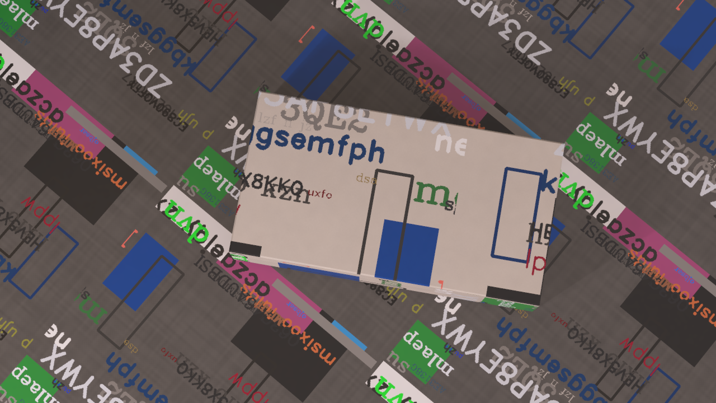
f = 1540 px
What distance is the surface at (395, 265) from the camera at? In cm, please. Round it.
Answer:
Around 84 centimetres
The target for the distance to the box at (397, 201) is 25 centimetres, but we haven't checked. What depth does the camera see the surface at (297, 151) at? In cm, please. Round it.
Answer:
Around 85 centimetres
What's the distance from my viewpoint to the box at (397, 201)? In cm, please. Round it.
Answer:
Around 85 centimetres
